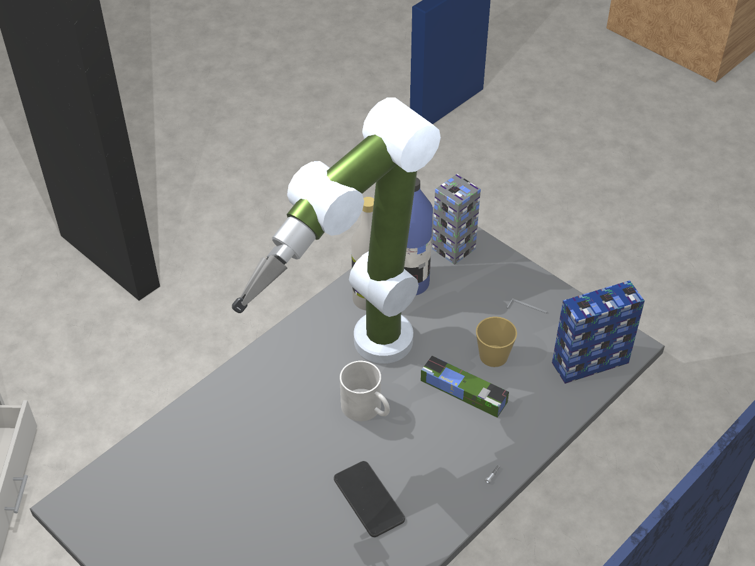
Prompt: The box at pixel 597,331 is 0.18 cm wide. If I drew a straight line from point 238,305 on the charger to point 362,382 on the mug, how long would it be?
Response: 0.43 meters

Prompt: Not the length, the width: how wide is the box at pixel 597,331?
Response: 0.18 cm can't be right. It looks like about 0.18 meters.

